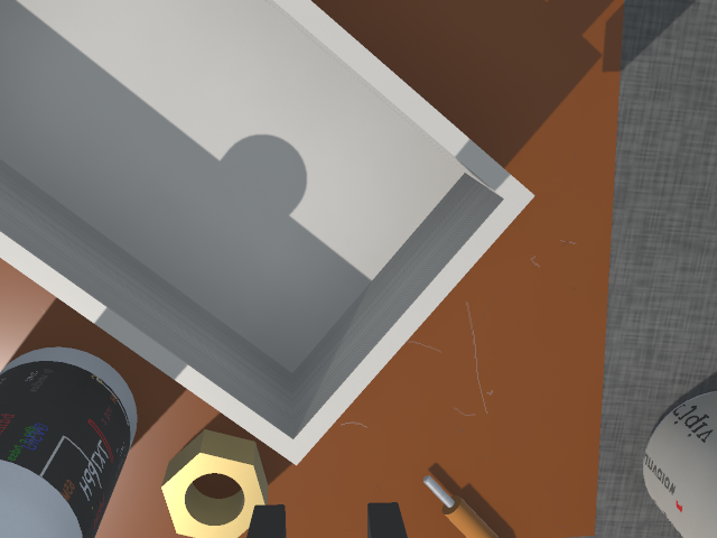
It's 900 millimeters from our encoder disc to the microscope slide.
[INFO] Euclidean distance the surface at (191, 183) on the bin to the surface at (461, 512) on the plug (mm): 182
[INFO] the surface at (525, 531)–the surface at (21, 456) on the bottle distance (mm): 226
